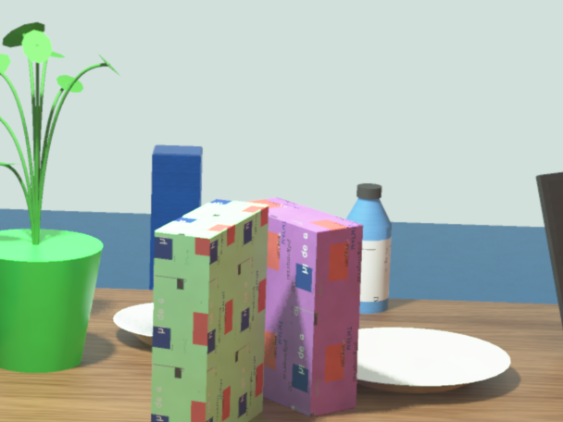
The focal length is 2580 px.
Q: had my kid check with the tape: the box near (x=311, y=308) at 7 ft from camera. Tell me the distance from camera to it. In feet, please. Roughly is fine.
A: 7 ft
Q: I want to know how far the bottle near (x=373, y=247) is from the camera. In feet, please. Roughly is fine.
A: ~8 ft
